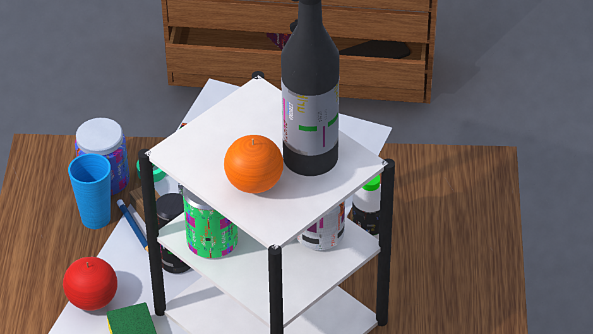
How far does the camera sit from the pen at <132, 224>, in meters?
2.76 m
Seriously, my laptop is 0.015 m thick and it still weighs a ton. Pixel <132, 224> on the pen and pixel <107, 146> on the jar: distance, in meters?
0.13 m
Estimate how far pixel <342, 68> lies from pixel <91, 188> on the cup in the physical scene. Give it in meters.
1.2 m
